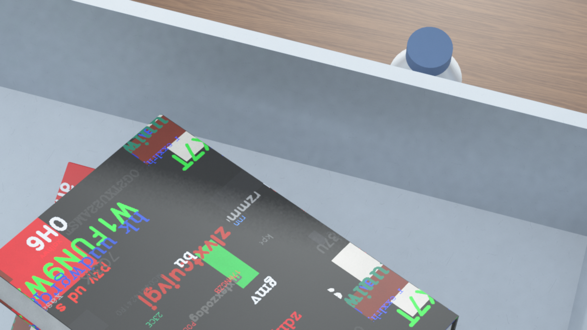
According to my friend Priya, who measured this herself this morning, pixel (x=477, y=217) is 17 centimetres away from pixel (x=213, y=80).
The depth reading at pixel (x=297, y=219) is 89 centimetres.
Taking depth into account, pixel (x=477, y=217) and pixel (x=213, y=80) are 17 centimetres apart.
